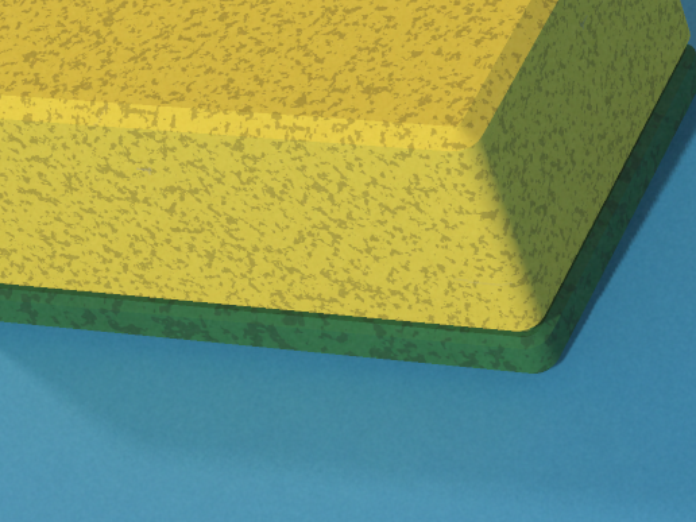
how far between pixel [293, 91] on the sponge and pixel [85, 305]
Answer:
Roughly 5.1 cm in a straight line.
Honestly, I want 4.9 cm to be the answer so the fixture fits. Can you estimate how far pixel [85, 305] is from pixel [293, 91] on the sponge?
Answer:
About 5.1 cm.
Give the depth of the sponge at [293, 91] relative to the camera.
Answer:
That's 48.3 cm.
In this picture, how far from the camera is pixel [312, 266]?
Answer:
The depth is 49.5 cm.
